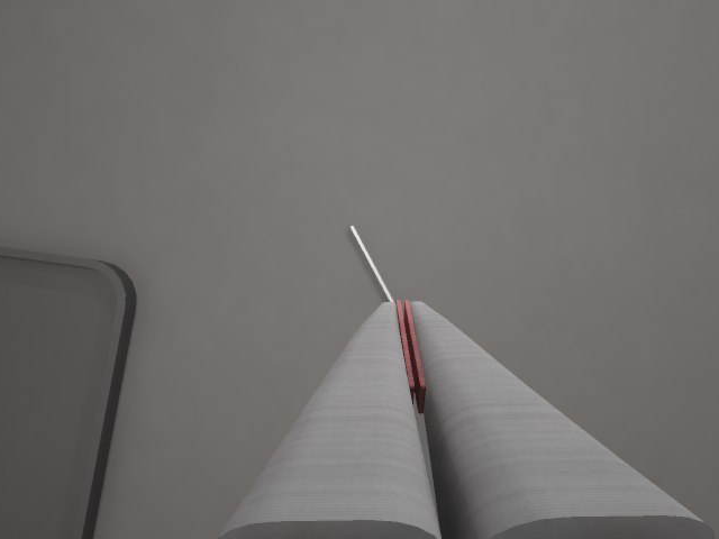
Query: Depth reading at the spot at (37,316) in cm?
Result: 20.6 centimetres
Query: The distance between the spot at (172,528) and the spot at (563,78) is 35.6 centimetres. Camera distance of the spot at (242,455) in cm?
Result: 20.6 centimetres
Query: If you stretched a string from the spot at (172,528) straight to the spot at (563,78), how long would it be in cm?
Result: 35.6 centimetres
